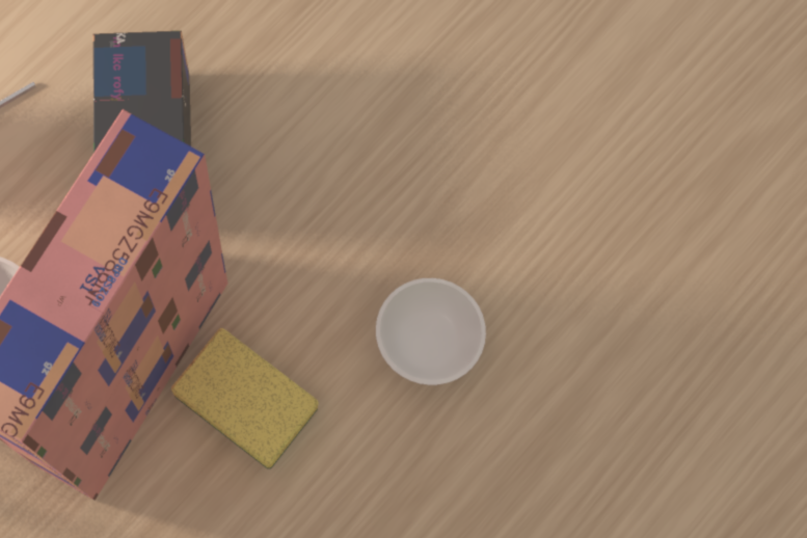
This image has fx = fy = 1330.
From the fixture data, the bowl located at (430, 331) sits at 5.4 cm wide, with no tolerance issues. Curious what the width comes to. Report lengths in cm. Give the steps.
Real size = 5.4 cm (given)
There's nothing to calculate: the width is 5.4 cm.
